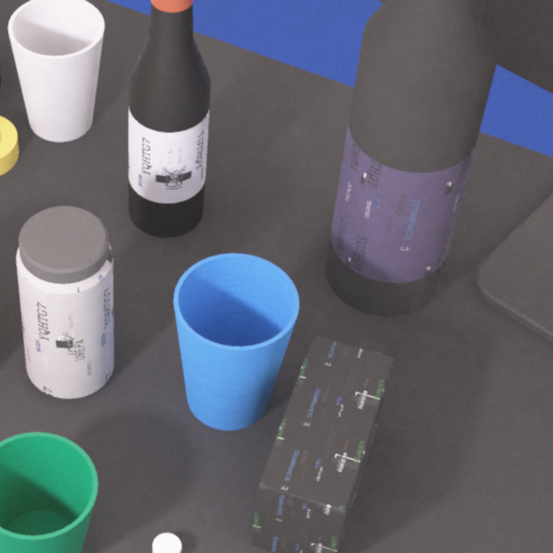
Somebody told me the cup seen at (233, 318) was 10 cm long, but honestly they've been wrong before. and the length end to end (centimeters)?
The true length of the cup seen at (233, 318), not its pixel size, is 12.4 cm.
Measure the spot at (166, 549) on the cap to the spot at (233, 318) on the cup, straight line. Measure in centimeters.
The straight-line distance between the spot at (166, 549) on the cap and the spot at (233, 318) on the cup is 17.7 cm.
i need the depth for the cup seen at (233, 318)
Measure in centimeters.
The cup seen at (233, 318) is at a depth of 104.4 cm.
